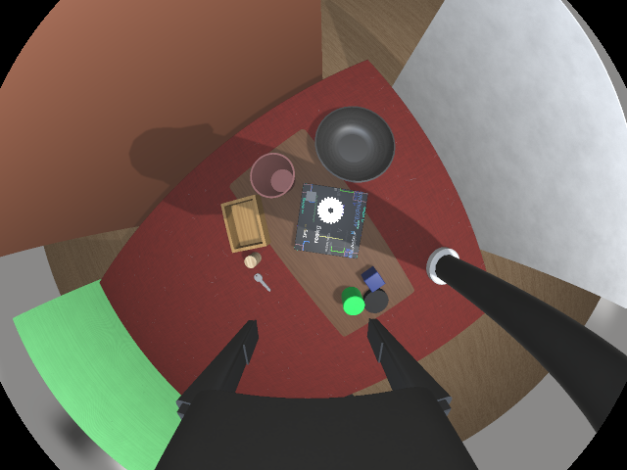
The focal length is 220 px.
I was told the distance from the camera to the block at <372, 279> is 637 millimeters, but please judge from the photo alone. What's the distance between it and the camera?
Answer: approx. 425 millimeters
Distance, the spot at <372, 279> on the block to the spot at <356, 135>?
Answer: approx. 306 millimeters
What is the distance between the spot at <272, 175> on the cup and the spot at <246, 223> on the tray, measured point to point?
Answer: approx. 120 millimeters
